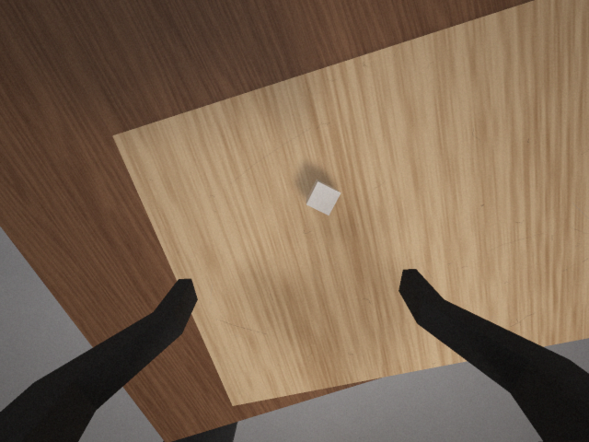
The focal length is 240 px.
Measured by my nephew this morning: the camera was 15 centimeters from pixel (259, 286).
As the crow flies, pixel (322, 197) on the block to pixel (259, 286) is 6.9 centimeters.
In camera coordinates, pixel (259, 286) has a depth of 15 centimeters.
